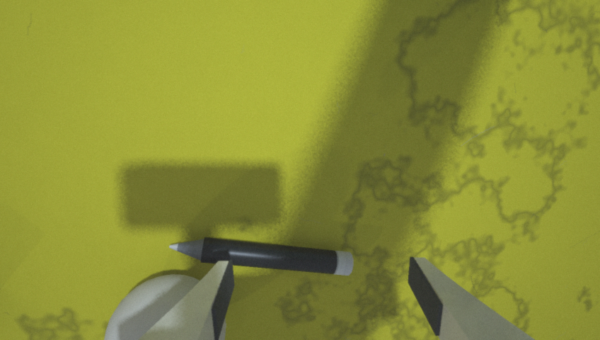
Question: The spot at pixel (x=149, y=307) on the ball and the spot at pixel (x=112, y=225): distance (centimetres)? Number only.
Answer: 6.5

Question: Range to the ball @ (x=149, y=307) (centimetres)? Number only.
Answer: 17.8

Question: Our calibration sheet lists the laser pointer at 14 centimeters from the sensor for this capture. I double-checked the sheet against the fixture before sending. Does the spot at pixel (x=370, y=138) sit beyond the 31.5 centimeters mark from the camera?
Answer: no

